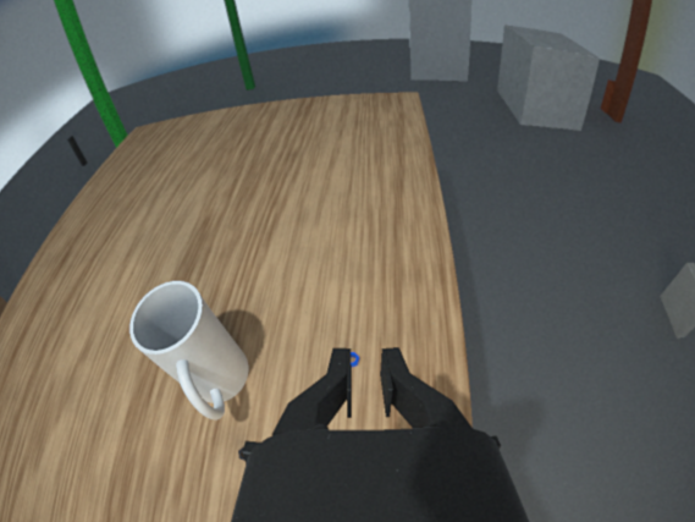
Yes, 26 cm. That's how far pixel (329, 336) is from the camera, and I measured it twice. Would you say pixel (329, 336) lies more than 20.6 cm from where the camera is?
Yes.
